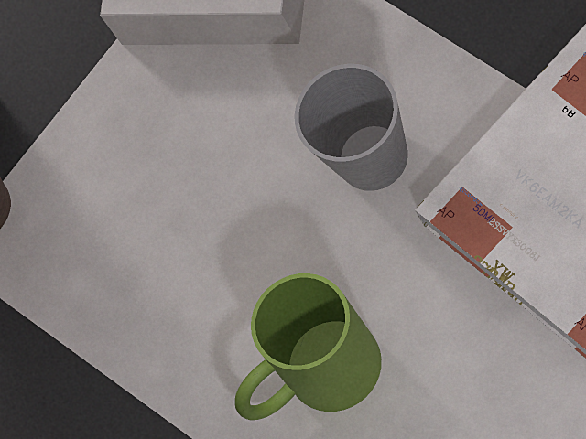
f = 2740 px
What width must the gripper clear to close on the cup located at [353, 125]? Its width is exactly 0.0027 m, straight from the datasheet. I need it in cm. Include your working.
0.0027 m can't be right, so I'll go by the picture.
Depth ≈ 183.1 cm
Edges: (301, 139), (400, 118)
Apparent span = √((400 − 301)² + (139 − 118)²) = 101 px
Real span = depth × apparent span / focal length = 183.1 × 101 / 2740 = 6.7 cm
